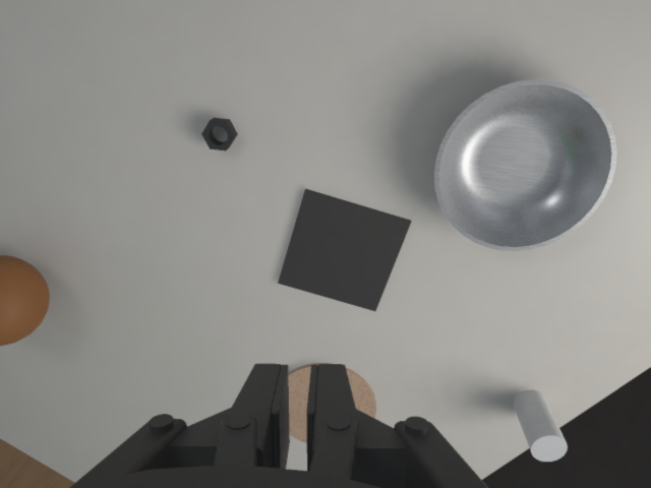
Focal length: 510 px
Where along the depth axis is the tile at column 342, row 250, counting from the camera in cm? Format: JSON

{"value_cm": 37.2}

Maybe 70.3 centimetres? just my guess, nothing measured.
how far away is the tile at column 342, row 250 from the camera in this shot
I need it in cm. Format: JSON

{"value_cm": 37.2}

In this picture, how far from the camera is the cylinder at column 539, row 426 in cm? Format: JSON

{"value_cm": 38.1}

